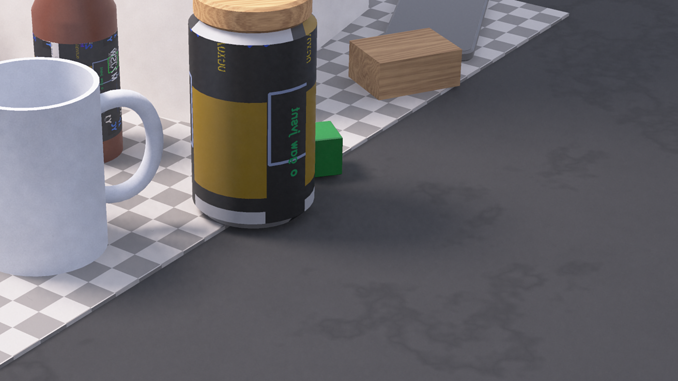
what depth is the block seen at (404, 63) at 103.2 centimeters
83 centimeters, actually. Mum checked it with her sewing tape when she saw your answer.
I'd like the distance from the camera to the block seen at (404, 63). 83 centimeters
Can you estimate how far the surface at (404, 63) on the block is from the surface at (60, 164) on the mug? 25.8 centimeters
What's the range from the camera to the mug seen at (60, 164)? 63.3 centimeters
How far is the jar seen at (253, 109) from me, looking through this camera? 66.4 centimeters
